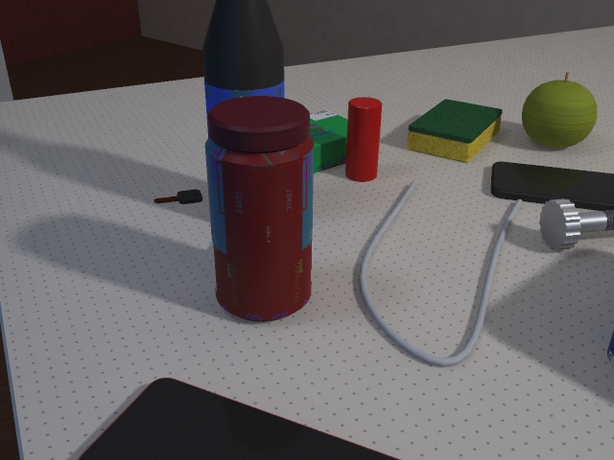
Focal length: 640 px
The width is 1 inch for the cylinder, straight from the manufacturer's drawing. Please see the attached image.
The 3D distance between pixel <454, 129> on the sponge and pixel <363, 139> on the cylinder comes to 4.1 inches.
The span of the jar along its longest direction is 4.7 inches.
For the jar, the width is 2.1 inches.
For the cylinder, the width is 1 inch.
